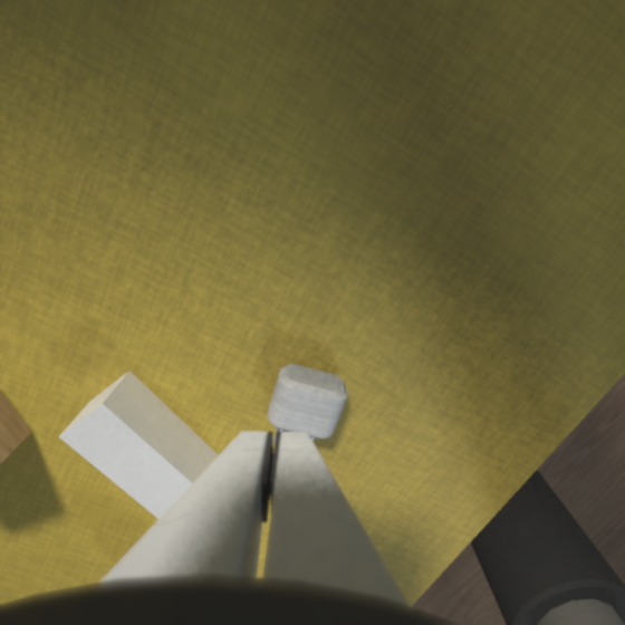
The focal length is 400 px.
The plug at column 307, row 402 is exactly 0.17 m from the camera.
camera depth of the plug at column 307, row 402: 0.17 m
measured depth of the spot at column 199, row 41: 0.14 m
